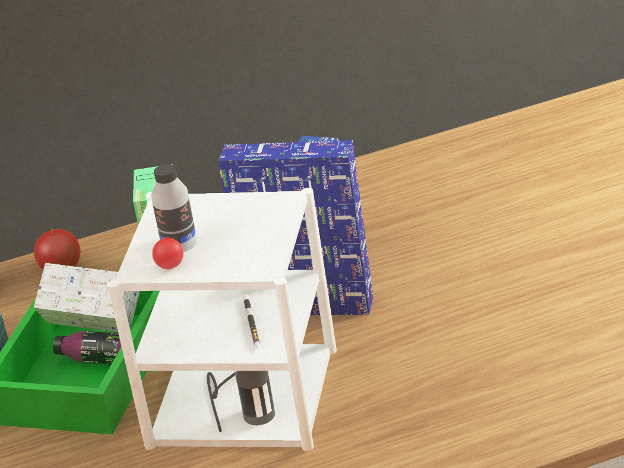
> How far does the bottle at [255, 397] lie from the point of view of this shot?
The depth is 2.51 meters.
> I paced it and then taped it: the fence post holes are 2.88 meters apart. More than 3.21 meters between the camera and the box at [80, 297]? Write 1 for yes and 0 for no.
0
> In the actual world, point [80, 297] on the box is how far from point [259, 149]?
~0.35 meters
